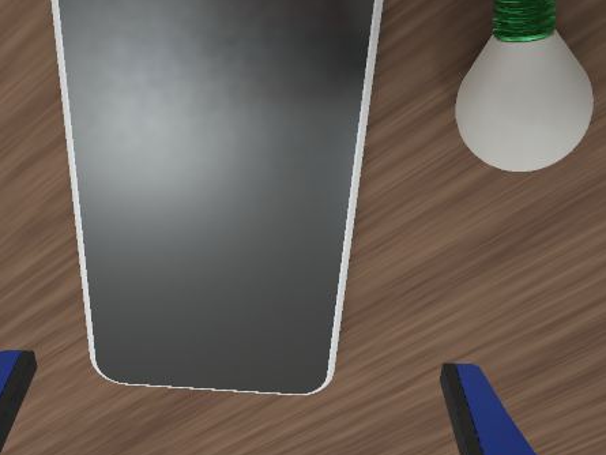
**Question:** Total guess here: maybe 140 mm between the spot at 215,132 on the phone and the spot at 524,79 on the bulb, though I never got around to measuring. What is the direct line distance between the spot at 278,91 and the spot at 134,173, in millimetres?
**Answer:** 40

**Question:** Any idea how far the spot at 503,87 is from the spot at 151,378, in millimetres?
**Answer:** 122

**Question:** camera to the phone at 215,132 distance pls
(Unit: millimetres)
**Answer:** 157

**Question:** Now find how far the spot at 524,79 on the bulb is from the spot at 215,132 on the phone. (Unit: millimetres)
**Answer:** 66

